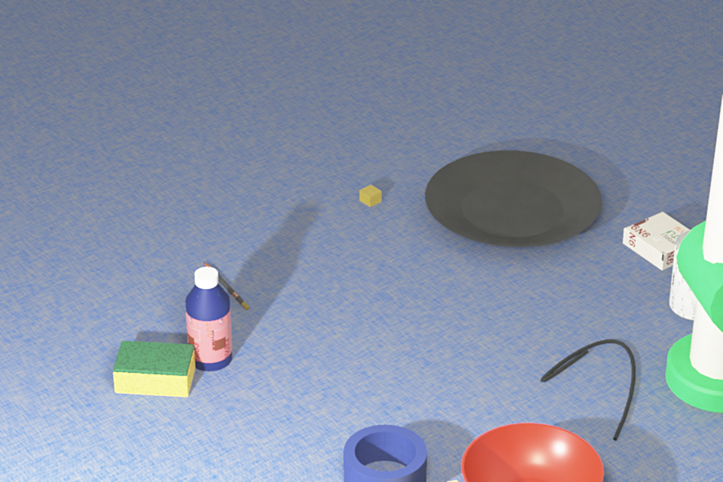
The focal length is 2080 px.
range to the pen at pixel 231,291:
2.9 meters
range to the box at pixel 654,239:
3 meters
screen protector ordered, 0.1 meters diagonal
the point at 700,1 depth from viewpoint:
3.6 meters
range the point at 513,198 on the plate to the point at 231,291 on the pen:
0.5 meters
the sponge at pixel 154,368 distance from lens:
2.7 meters
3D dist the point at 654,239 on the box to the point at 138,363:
0.8 meters
